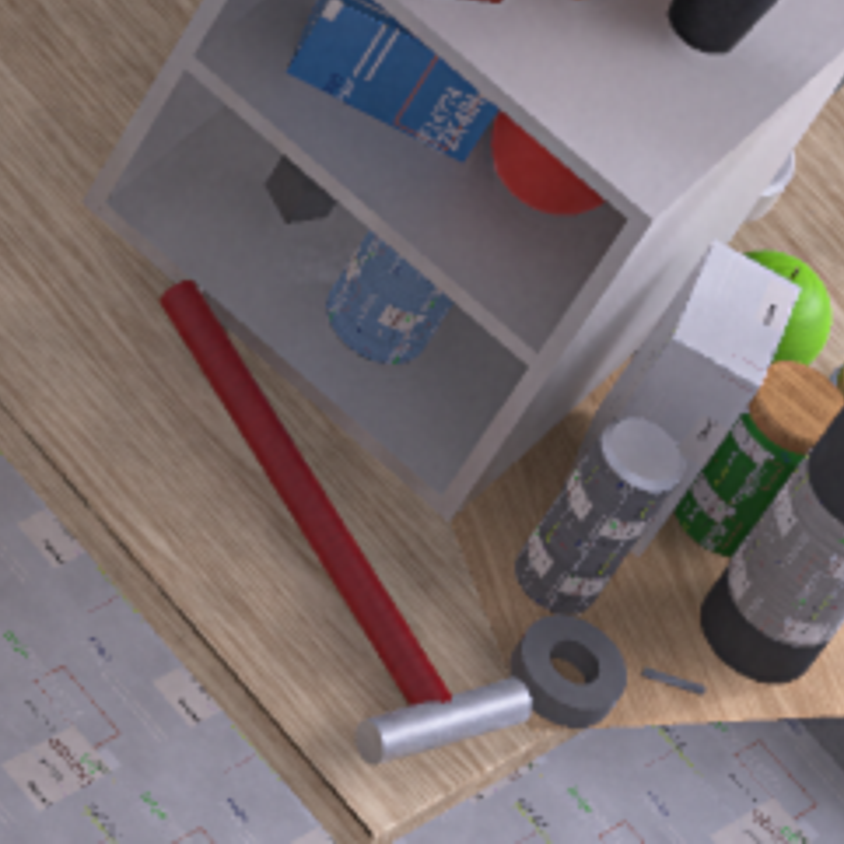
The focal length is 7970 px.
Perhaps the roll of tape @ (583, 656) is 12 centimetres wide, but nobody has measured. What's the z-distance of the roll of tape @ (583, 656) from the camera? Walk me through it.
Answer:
Real size ≈ 6.6 cm
Endpoints: (527, 631), (607, 710)
Size in the image = √((607 - 527)² + (710 - 631)²) = 112 px
Distance from the camera = focal length · real size / size in the image = 7970 · 6.6 / 112 = 469.7 cm
